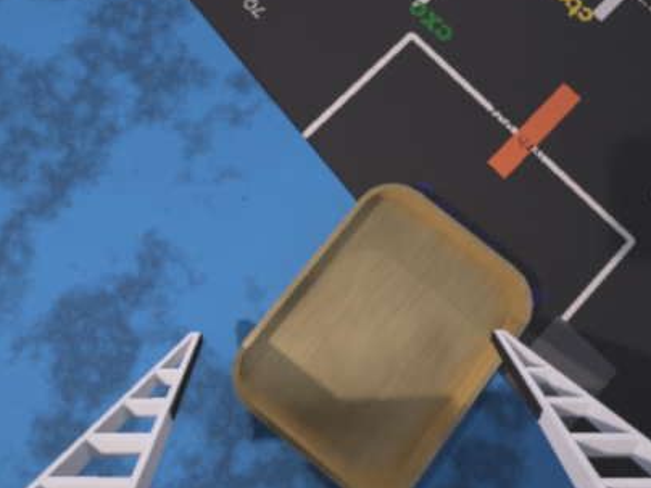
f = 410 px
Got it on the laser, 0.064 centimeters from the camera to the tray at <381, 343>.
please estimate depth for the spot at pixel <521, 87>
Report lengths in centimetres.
20.4 centimeters.

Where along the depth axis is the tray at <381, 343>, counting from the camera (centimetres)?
0.064 centimeters can't be right. It looks like about 17.3 centimeters.

